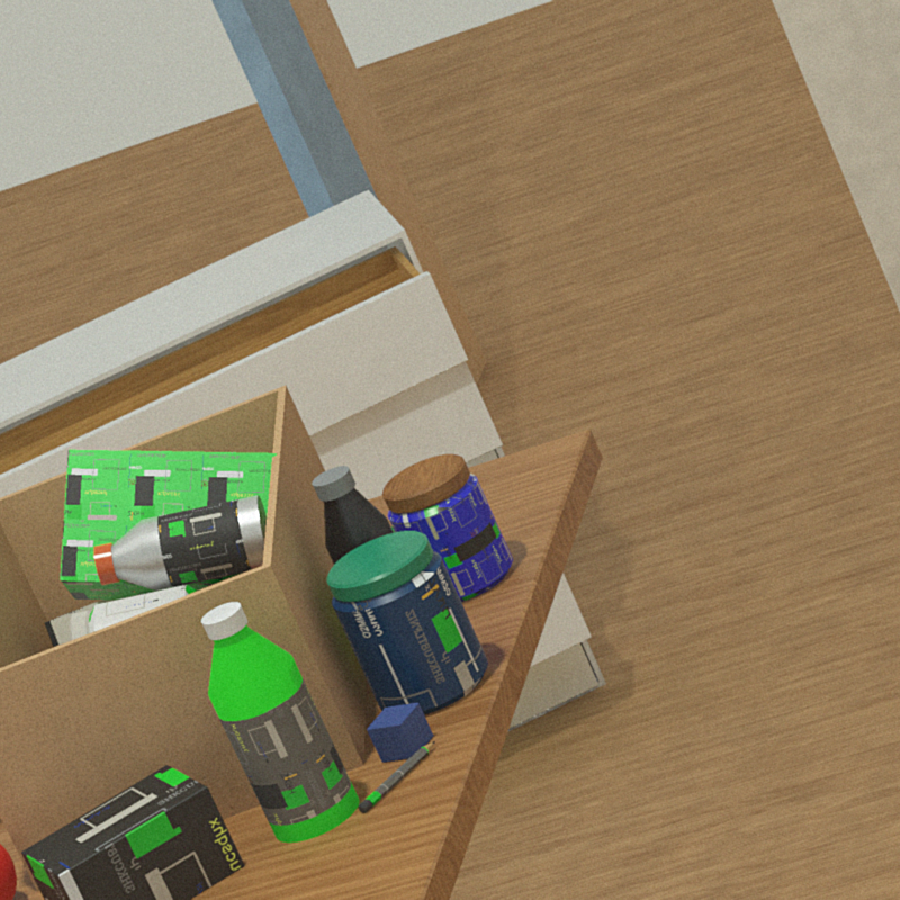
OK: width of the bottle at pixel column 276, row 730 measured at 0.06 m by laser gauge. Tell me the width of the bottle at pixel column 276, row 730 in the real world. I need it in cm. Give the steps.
Physical size: about 6.0 cm, as given
No estimate is needed, so the answer is 6.0 cm.
